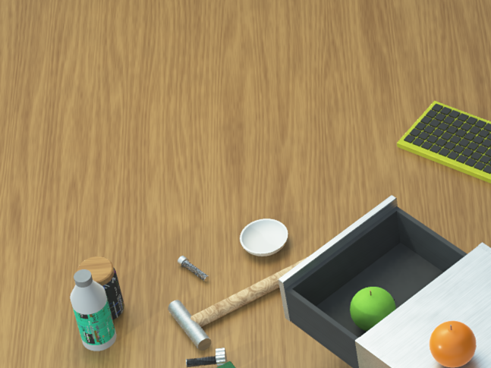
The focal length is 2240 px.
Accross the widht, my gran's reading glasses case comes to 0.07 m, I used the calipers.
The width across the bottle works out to 0.06 m.
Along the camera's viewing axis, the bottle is 3.81 m out.
